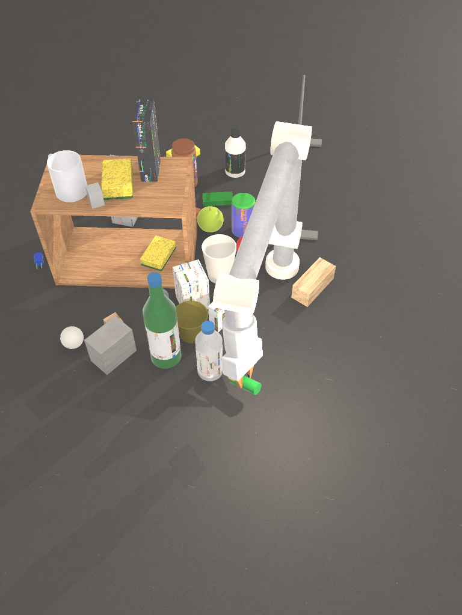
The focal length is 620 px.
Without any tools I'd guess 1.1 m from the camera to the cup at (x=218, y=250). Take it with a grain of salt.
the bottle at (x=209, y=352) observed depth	1.41 m
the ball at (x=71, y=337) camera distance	1.53 m
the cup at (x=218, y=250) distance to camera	1.69 m
